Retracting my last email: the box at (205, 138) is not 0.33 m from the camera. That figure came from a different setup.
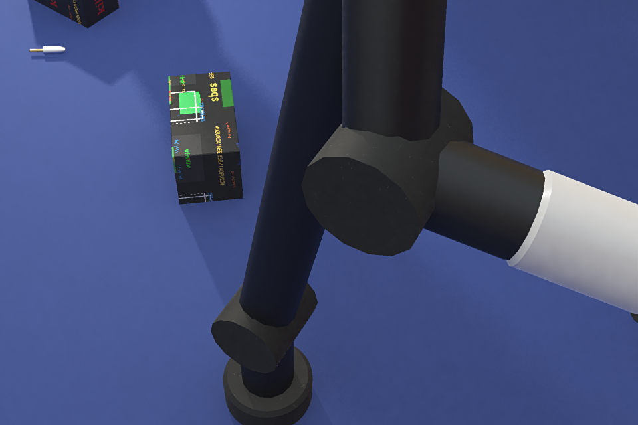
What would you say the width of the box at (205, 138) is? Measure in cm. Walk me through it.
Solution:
Depth ≈ 88.7 cm
Endpoints: (171, 140), (237, 134)
Apparent span = √((237 - 171)² + (140 - 134)²) = 66 px
Focal length ≈ 830 px
Physical span = depth · apparent span / focal length = 88.7 · 66 / 830 = 7.1 cm
